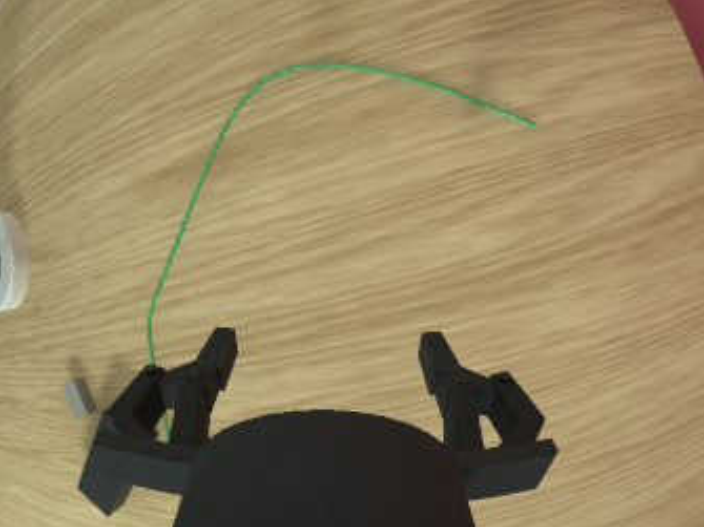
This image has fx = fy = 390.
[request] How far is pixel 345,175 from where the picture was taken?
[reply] 20.5 centimetres
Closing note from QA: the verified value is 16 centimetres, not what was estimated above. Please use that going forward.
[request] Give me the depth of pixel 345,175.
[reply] 16 centimetres
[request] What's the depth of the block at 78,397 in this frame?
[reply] 18.7 centimetres
